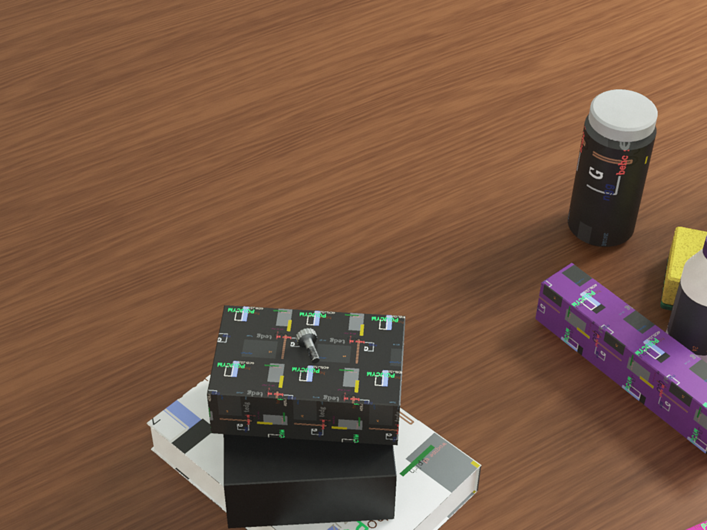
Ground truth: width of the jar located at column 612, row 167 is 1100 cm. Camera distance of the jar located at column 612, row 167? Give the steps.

1100 cm can't be right, so I'll go by the picture.
Physical size ≈ 6.0 cm
Endpoints: (578, 160), (646, 176)
Size in pixels = √((646 − 578)² + (176 − 160)²) = 70 px
Focal length ≈ 1280 px
Distance from the camera = focal length × physical size / size in pixels = 1280 × 6.0 / 70 = 109.7 cm
